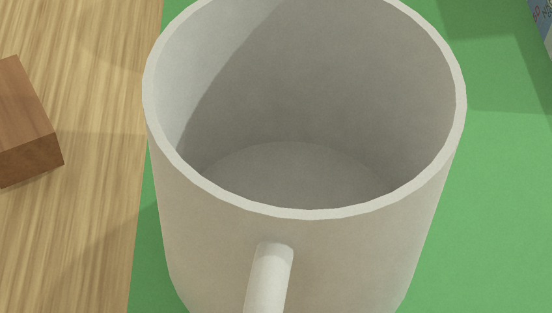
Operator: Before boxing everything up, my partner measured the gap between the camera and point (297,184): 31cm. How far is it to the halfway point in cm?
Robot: That would be 15.5cm.
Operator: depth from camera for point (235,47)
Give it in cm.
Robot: The depth is 27.3cm.
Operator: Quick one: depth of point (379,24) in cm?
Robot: 26cm.
